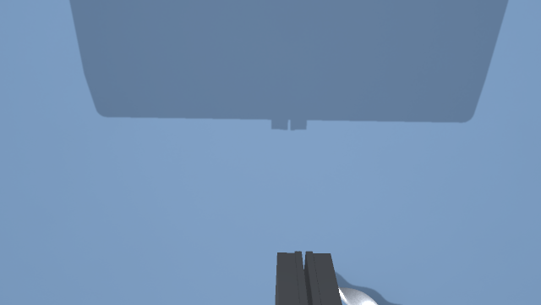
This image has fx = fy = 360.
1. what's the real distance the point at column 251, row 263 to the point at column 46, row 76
0.115 m
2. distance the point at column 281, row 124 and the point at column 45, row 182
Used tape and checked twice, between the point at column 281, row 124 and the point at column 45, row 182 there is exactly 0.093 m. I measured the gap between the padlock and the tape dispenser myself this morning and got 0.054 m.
0.093 m
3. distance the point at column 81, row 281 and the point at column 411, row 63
0.162 m
